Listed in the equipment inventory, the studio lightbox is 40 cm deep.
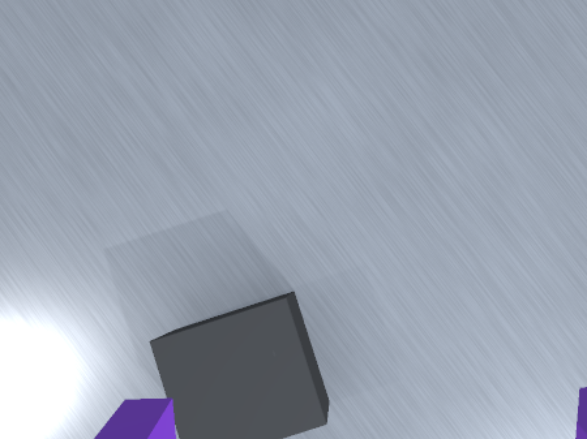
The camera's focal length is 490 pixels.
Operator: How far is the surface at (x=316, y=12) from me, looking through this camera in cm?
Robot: Approximately 21.9 cm.
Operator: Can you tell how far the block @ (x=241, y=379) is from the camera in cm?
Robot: Approximately 18.3 cm.
